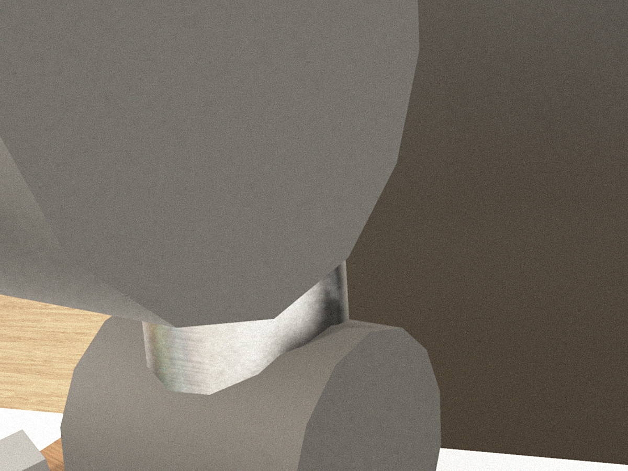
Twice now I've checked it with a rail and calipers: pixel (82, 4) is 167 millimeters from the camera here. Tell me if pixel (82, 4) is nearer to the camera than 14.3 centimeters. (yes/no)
No.
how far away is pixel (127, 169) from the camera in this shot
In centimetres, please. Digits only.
17.9
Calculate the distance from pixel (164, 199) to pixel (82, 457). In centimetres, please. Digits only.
36.5
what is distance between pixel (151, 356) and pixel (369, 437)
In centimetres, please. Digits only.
11.9
